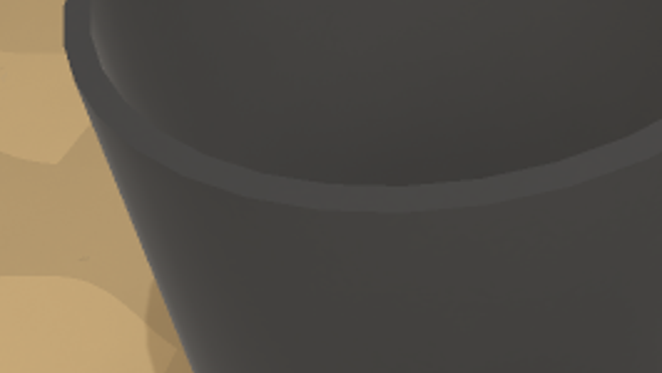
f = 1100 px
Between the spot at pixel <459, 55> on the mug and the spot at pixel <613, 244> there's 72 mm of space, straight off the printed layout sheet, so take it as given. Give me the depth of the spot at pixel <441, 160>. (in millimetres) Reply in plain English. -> The distance from the camera to the spot at pixel <441, 160> is 168 mm.
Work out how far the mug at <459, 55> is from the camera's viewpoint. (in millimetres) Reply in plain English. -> The camera depth at the mug at <459, 55> is 154 mm.
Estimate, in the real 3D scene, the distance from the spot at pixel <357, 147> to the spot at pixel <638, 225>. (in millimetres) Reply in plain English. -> Taking depth into account, the spot at pixel <357, 147> and the spot at pixel <638, 225> are 80 mm apart.
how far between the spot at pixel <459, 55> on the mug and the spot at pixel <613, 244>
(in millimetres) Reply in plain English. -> Going straight from the spot at pixel <459, 55> on the mug to the spot at pixel <613, 244> covers 72 mm.
